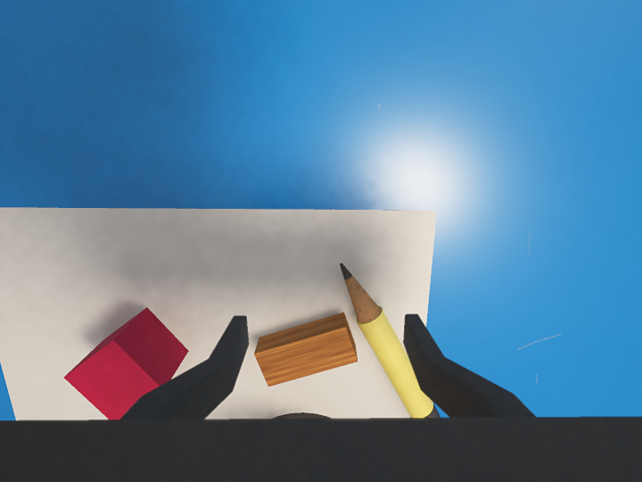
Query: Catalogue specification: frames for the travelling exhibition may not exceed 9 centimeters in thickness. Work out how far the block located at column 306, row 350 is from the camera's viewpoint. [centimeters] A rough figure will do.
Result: 20
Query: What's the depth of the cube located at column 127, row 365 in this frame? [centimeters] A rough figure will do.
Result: 18
